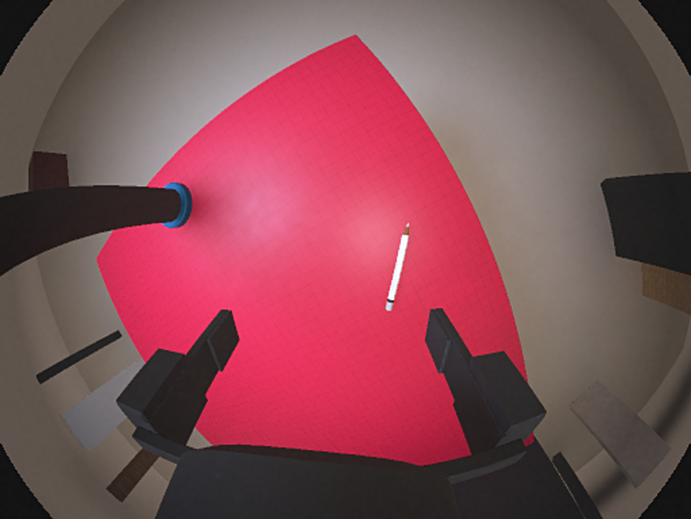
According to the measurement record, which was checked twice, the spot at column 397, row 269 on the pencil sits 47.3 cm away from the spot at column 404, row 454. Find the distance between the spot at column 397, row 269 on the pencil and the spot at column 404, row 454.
47.3 cm
